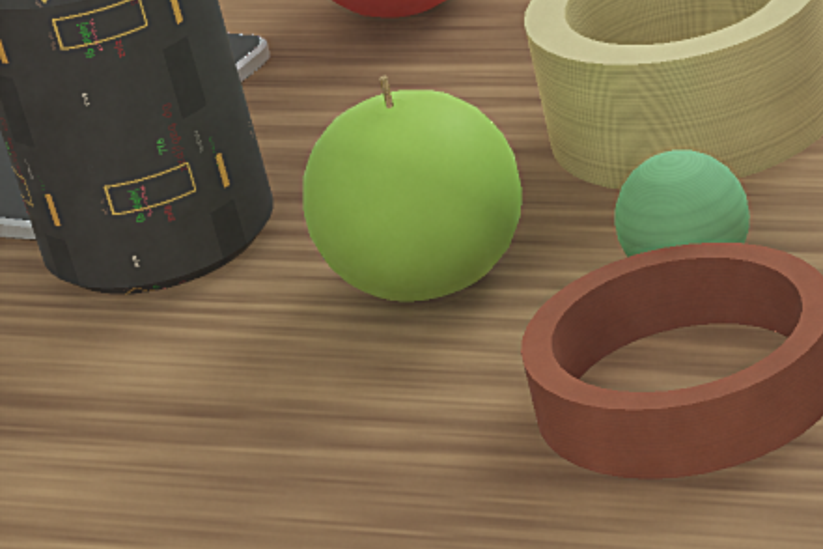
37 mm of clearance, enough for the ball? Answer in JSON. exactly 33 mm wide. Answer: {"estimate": true}
